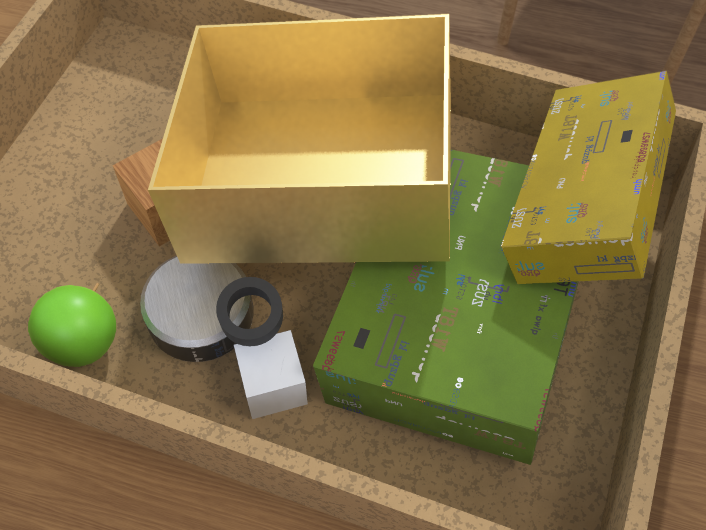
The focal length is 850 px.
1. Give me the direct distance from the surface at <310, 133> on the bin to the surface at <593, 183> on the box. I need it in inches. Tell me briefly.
9.2 in
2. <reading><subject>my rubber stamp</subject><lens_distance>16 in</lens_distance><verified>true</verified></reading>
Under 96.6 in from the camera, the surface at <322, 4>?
yes
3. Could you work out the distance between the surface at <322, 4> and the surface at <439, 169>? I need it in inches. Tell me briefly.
About 60.2 in, straight-line.
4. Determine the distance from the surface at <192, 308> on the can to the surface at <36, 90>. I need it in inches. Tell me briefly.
Looks like 11.4 in.
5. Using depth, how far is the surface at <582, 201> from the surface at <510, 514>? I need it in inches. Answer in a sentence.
I get 8.9 in.
